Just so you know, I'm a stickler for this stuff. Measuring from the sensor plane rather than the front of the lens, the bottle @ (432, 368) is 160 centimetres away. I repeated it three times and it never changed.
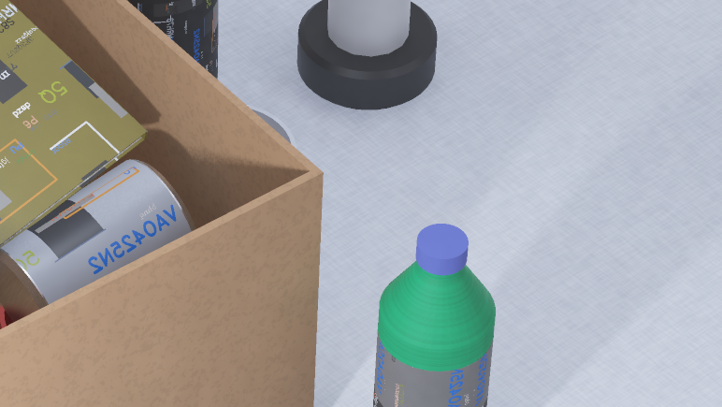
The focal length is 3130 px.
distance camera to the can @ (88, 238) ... 160 centimetres
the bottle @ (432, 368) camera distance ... 160 centimetres
